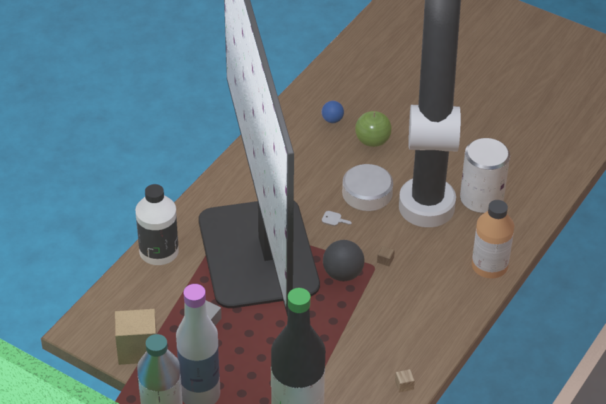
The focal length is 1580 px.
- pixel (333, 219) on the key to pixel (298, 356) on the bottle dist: 0.5 metres
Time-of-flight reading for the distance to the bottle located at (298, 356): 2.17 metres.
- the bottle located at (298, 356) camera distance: 2.17 metres
